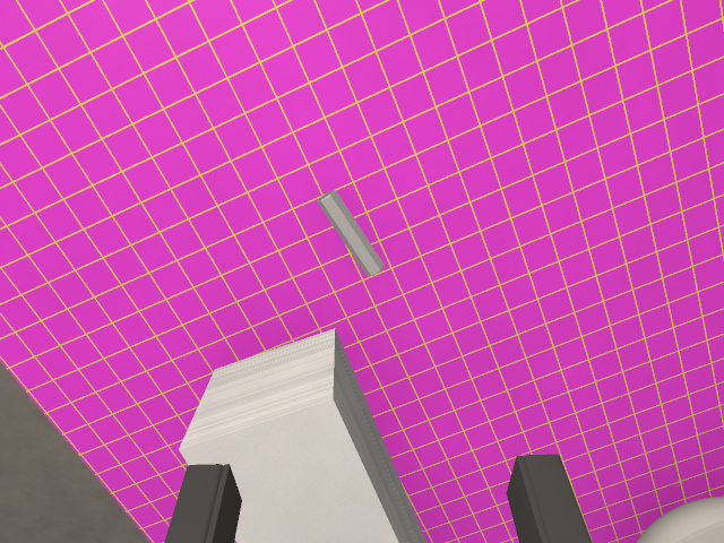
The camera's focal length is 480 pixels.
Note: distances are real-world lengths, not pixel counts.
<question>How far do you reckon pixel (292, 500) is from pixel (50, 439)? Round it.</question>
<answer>138 centimetres.</answer>
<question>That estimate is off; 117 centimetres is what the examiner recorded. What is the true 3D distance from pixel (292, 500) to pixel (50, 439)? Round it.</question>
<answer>117 centimetres.</answer>
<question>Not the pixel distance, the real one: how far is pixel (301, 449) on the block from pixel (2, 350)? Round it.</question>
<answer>11 centimetres.</answer>
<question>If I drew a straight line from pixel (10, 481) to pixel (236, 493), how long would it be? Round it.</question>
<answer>132 centimetres.</answer>
